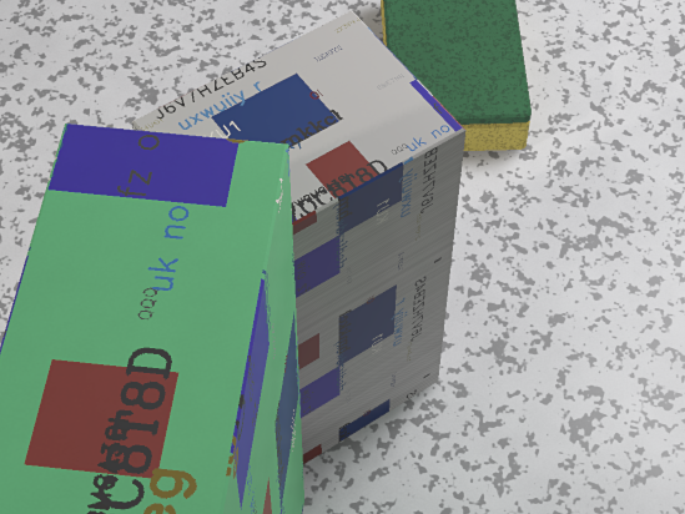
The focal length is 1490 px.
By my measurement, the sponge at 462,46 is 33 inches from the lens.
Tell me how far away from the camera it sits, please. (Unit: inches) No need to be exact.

33

